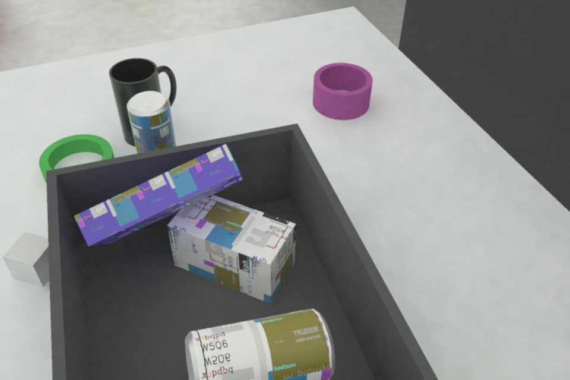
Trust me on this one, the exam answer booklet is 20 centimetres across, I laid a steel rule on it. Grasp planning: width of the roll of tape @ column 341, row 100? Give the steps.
Distance: about 90.8 cm
Opposite edges: (313, 89), (370, 92)
Apparent span = sqrt((370 - 313)^2 + (92 - 89)^2) = 57 px
Focal length: about 570 px
Real span = distance * apparent span / focal length = 90.8 * 57 / 570 = 9.1 cm
